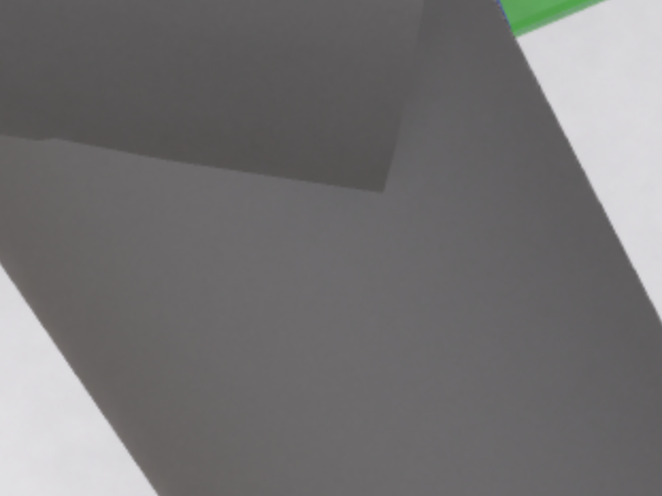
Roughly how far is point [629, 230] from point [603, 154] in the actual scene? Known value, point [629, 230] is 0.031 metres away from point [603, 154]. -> 0.031 metres
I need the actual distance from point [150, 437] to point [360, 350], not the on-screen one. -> roughly 0.029 metres
